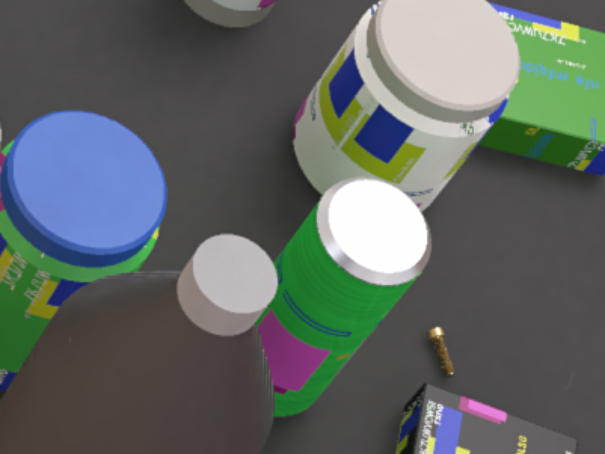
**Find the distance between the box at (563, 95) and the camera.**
approximately 140.6 cm

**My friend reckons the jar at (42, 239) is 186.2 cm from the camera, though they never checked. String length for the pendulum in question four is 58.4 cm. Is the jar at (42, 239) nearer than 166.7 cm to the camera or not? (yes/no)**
yes

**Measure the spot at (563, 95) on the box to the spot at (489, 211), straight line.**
approximately 7.3 cm

